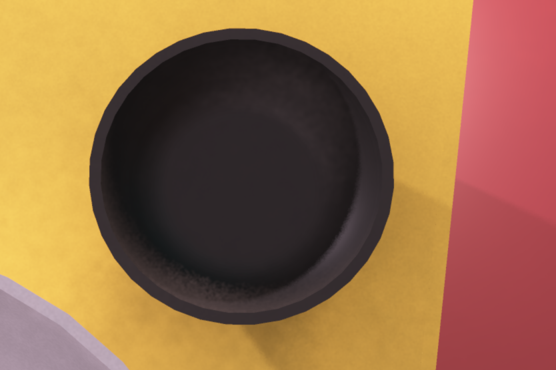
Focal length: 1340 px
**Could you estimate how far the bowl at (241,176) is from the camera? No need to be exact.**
0.36 metres.

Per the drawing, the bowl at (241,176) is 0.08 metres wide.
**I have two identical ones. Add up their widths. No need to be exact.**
0.16 metres.

